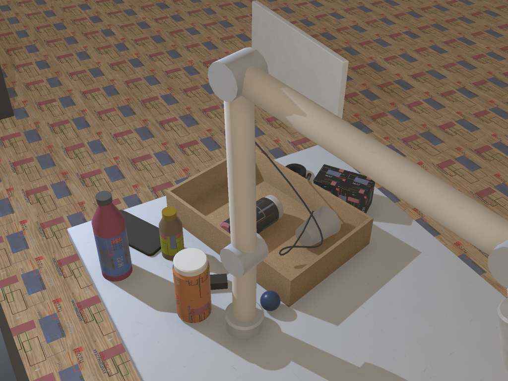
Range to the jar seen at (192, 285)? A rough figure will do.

110 cm

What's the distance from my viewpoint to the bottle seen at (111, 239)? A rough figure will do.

118 cm

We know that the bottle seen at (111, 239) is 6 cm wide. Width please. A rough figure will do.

6 cm

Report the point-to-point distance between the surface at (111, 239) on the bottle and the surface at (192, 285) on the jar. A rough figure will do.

20 cm

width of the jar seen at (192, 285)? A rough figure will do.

6 cm

